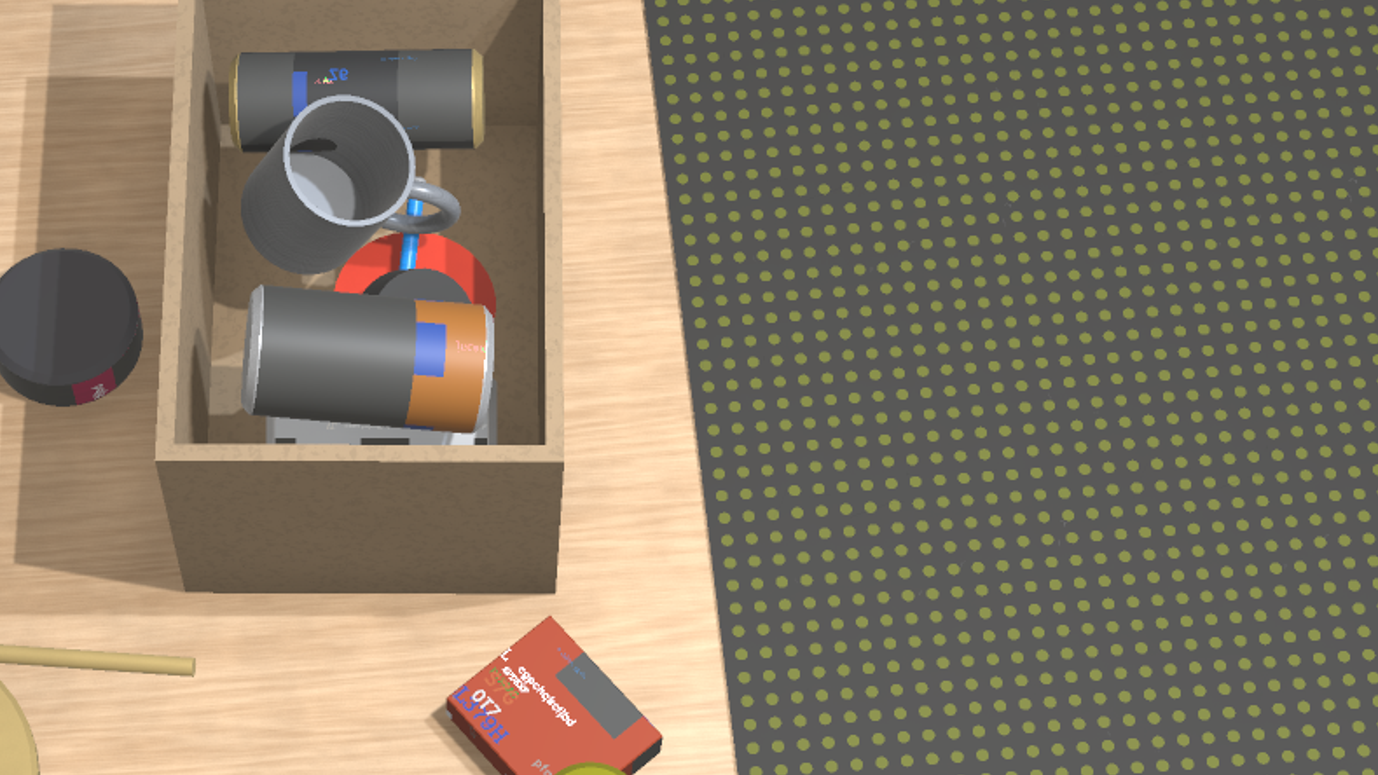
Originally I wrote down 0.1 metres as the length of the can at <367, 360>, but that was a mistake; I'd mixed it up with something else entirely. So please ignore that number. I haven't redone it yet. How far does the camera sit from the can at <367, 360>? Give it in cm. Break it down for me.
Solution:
Physical size ≈ 12.3 cm
Endpoints: (245, 348), (491, 371)
Apparent size = sqrt((491 - 245)^2 + (371 - 348)^2) = 247 px
Focal length ≈ 3030 px
Depth = focal length * physical size / apparent size = 3030 * 12.3 / 247 = 150.9 cm
